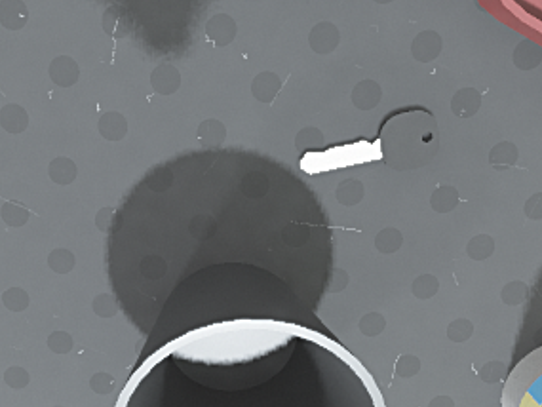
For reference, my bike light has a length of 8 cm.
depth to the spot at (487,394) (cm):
31
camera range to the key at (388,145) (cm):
27
